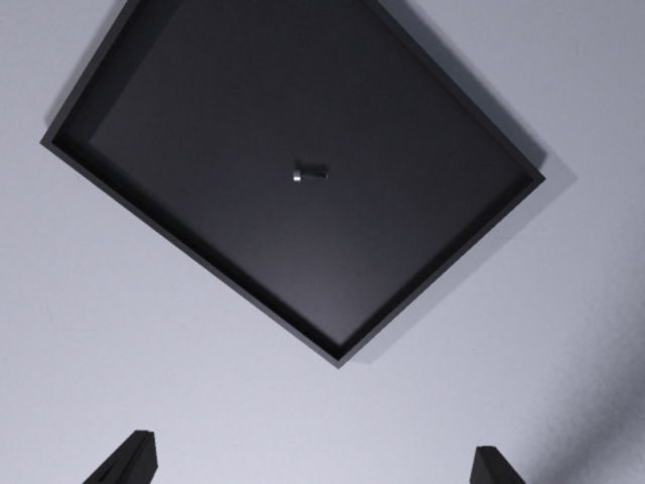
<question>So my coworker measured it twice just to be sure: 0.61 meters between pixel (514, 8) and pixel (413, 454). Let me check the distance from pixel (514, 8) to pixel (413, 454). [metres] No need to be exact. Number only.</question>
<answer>0.61</answer>
